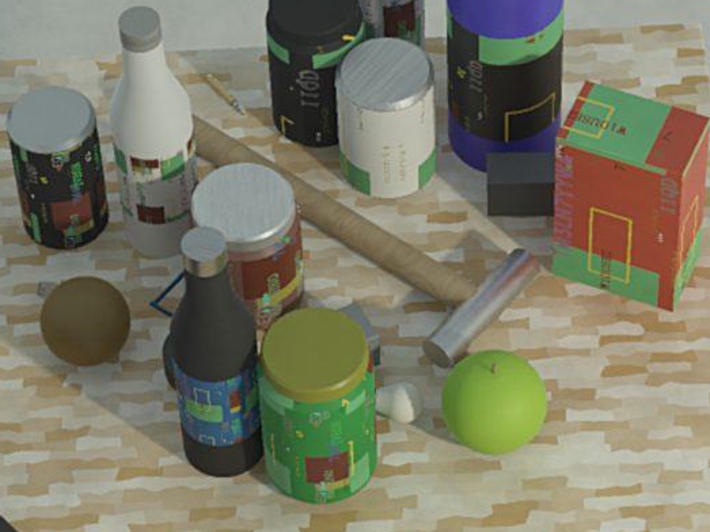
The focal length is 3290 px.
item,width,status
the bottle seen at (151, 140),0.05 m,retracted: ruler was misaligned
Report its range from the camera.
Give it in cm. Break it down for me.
Real span ≈ 5.9 cm
Opposite edges: (112, 137), (191, 126)
Span in pixels = √((191 - 112)² + (137 - 126)²) = 80 px
Depth = focal length × real span / span in pixels = 3290 × 5.9 / 80 = 242.6 cm
